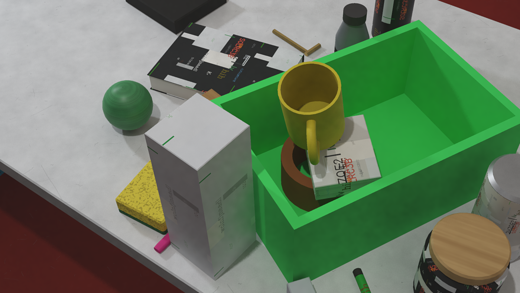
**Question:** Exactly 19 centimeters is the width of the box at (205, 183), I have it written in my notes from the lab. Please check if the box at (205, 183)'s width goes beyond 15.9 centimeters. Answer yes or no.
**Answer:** yes

